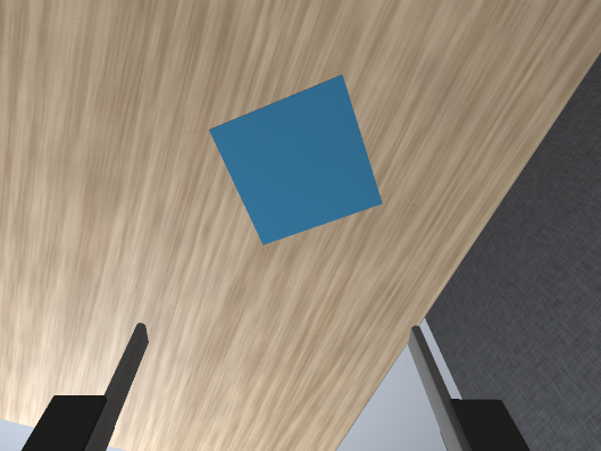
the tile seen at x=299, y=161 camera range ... 0.33 metres
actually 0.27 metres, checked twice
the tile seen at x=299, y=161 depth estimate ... 0.27 metres
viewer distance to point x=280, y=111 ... 0.26 metres
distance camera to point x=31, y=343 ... 0.33 metres
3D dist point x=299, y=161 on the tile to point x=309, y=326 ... 0.13 metres
